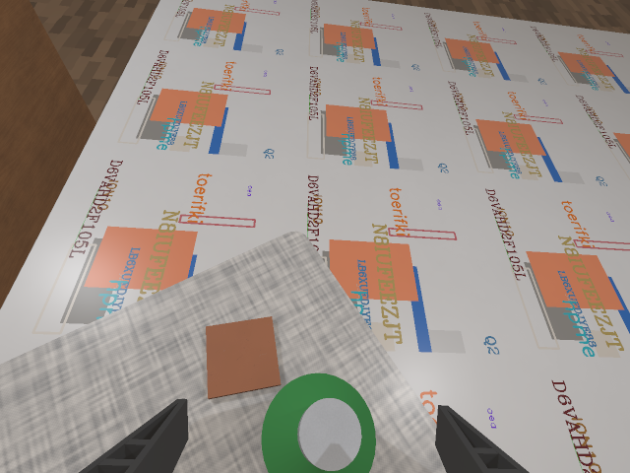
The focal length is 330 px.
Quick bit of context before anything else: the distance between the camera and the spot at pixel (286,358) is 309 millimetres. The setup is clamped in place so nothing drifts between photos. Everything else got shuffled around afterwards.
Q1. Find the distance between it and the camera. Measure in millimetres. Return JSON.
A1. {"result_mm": 309}

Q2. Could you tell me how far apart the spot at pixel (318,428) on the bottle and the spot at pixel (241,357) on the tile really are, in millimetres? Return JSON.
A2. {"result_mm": 157}

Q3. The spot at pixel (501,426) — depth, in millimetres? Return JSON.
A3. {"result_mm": 300}

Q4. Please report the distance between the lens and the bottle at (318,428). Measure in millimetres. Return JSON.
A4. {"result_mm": 159}

